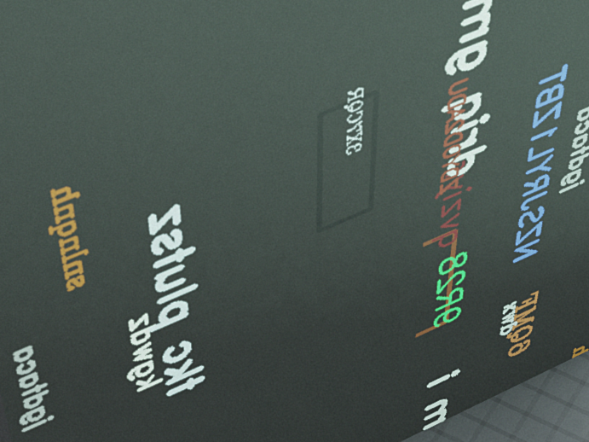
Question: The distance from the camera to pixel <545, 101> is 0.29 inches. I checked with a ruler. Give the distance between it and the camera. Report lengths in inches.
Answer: That 0.29 inches doesn't fit this picture. I'd estimate 14.2 inches.

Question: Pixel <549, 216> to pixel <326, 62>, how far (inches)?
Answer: approx. 3.9 inches

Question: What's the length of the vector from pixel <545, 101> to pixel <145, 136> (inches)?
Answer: approx. 4 inches

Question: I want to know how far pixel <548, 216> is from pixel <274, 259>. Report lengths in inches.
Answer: approx. 3.1 inches

